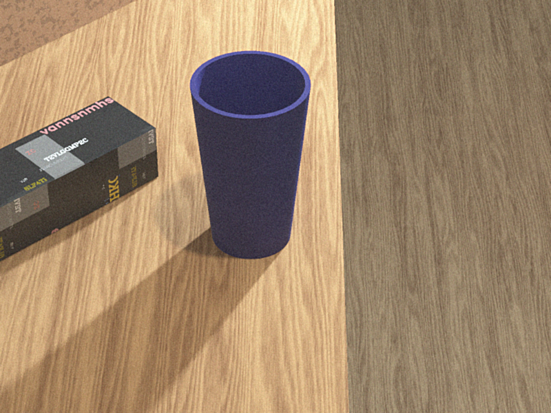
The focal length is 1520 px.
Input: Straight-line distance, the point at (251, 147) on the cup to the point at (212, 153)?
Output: About 2.5 centimeters.
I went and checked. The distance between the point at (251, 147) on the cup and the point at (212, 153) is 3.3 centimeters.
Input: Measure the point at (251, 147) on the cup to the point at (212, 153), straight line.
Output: 3.3 centimeters.
